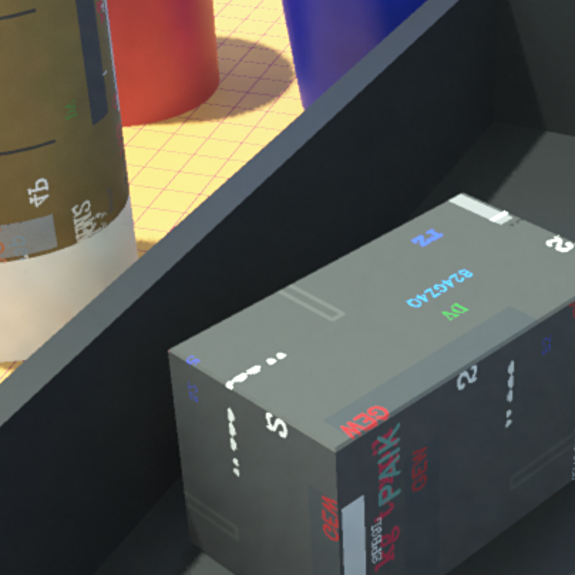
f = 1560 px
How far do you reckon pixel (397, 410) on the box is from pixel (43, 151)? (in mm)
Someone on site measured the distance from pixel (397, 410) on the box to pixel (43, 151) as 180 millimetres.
180 millimetres.
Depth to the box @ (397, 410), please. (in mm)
~402 millimetres.
